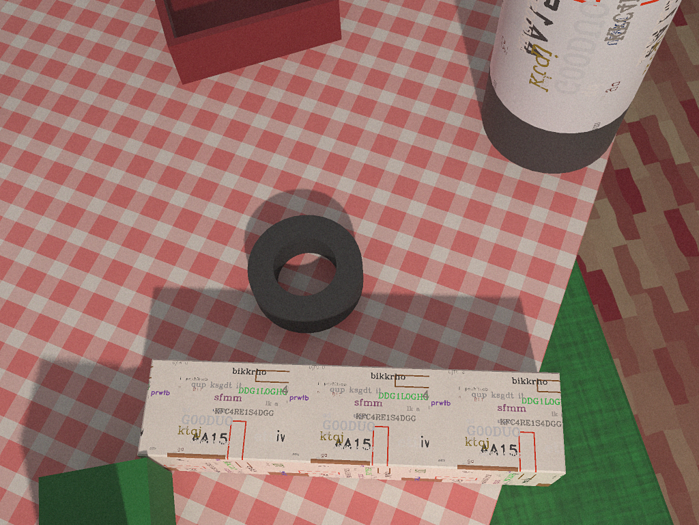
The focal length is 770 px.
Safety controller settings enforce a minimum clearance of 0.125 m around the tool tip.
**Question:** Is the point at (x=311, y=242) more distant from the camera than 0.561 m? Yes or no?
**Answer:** No.

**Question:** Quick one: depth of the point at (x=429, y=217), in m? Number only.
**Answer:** 0.417

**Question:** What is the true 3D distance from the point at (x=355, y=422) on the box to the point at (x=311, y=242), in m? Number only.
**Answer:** 0.105

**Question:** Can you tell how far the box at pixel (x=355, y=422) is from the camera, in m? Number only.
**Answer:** 0.334

